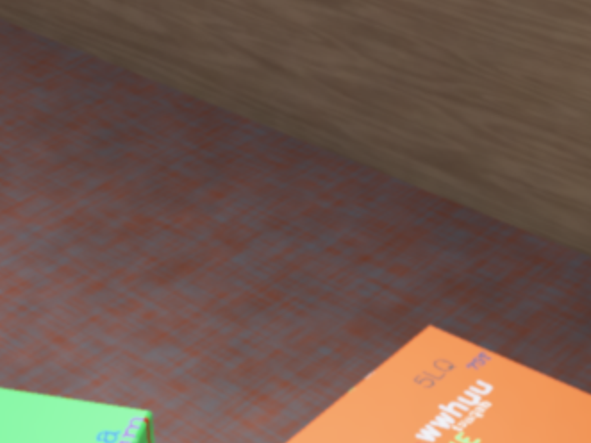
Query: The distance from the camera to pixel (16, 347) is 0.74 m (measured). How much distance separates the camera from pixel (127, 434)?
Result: 0.355 m.
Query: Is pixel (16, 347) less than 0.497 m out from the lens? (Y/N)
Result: N.
